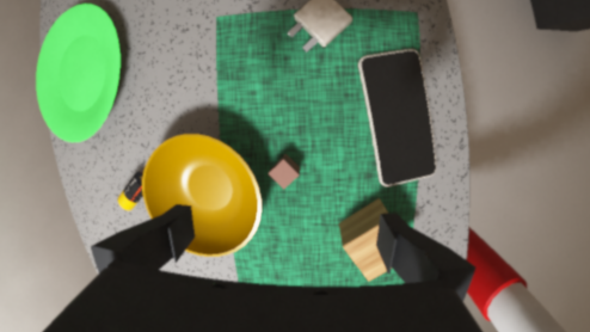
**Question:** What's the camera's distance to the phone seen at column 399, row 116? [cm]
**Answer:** 28

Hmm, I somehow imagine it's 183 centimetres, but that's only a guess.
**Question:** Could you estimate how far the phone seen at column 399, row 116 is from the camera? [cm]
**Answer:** 28

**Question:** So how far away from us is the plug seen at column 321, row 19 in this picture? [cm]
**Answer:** 25

